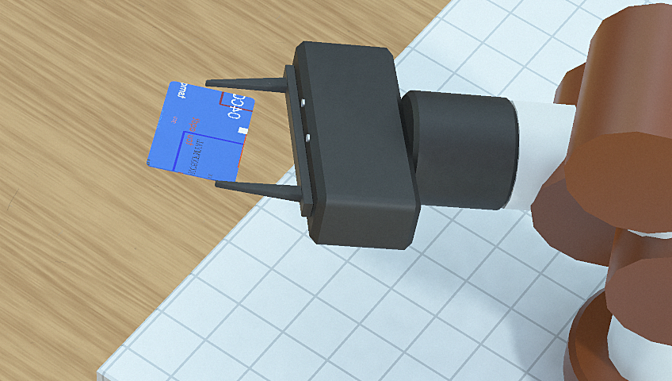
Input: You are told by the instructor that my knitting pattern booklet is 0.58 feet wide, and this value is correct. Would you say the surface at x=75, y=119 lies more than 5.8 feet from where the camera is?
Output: Yes.
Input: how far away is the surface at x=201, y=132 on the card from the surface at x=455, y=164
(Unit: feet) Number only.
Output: 0.5
